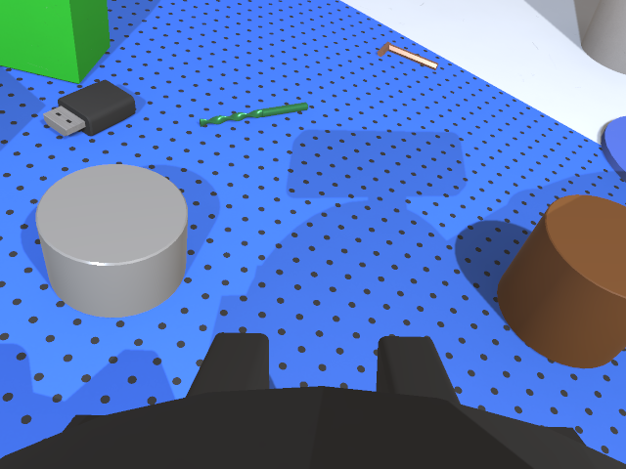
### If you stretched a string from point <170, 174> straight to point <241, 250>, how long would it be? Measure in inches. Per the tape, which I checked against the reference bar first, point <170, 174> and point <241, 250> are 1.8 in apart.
1.8 in

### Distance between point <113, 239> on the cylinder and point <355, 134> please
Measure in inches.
5.3 in

